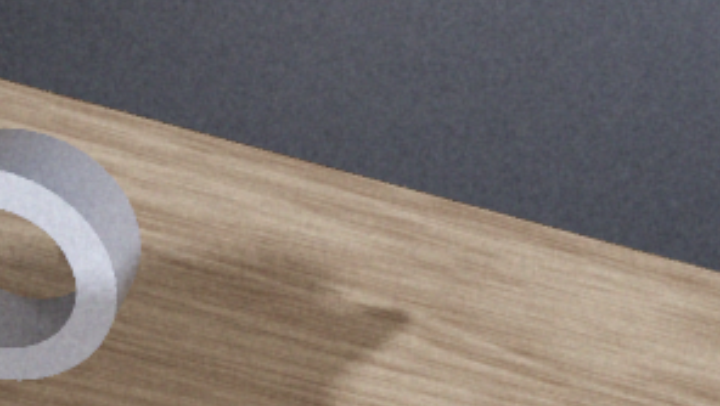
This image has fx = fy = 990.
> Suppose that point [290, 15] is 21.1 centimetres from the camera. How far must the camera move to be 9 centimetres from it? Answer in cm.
12.1
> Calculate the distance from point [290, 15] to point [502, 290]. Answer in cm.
8.2
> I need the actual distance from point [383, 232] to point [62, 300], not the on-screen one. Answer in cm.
8.1
